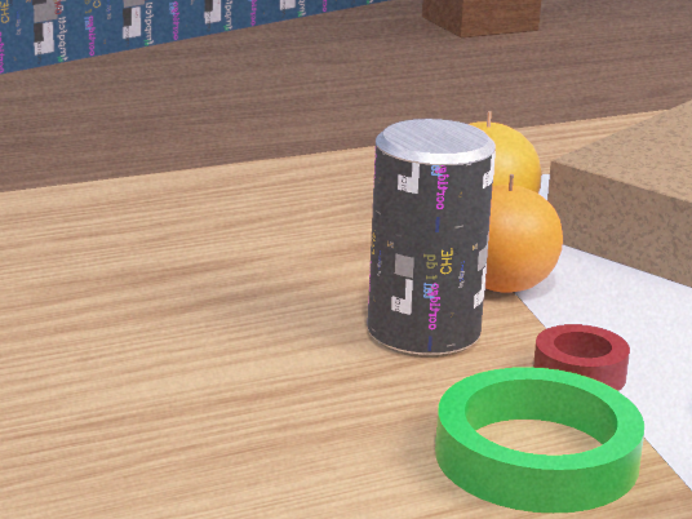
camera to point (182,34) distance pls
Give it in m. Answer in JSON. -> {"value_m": 3.78}
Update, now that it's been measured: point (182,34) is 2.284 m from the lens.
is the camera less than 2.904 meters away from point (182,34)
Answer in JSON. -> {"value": true}
